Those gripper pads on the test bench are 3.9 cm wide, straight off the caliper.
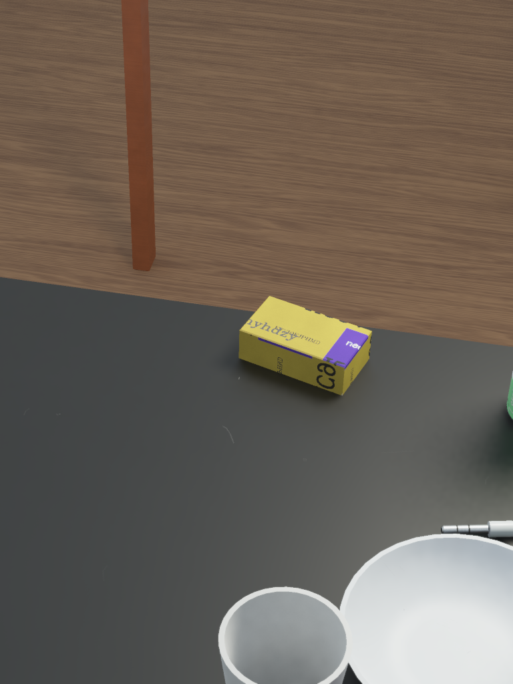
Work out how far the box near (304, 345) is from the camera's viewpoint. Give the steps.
Real size ≈ 9.0 cm
Opposite edges: (245, 323), (363, 365)
Apparent size = √((363 − 245)² + (365 − 323)²) = 125 px
Focal length ≈ 1370 px
Distance from the camera = focal length × real size ÷ apparent size = 1370 × 9.0 ÷ 125 = 98.6 cm
